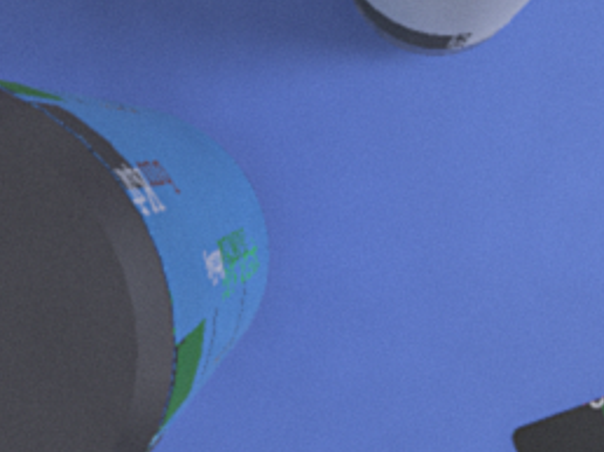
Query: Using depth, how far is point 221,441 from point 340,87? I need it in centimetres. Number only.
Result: 10.1
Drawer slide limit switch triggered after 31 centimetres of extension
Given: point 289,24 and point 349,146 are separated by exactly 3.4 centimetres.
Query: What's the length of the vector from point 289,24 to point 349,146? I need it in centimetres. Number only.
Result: 3.4
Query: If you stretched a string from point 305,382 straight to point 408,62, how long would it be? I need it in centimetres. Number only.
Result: 9
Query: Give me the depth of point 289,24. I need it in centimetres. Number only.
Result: 22.4
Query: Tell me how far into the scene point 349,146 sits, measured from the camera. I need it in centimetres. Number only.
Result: 22.5
